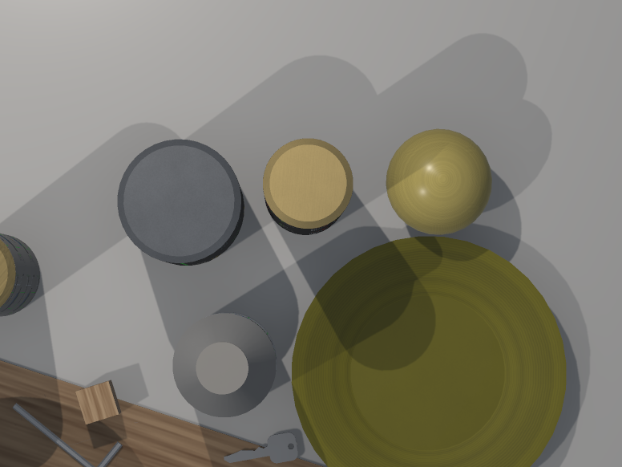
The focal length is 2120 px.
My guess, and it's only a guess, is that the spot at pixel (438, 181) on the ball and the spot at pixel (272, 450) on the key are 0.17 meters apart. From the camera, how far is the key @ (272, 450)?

1.36 meters

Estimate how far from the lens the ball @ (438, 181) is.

1.3 meters

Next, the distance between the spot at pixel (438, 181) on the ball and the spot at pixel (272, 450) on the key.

0.21 meters

